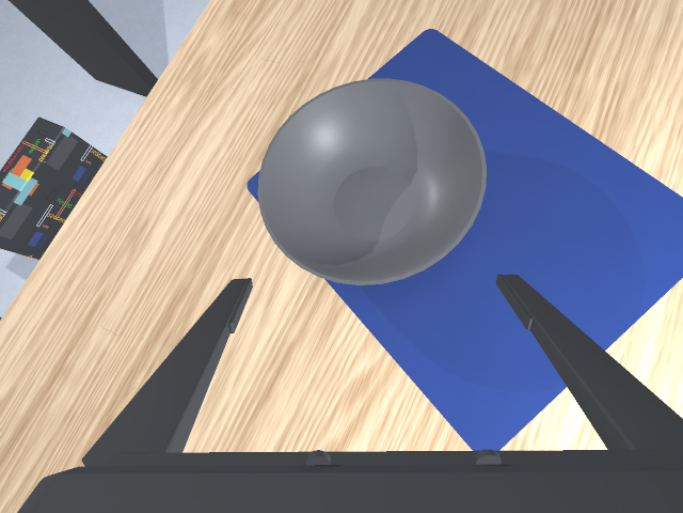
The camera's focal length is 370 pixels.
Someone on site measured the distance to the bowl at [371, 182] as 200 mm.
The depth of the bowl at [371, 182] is 200 mm.
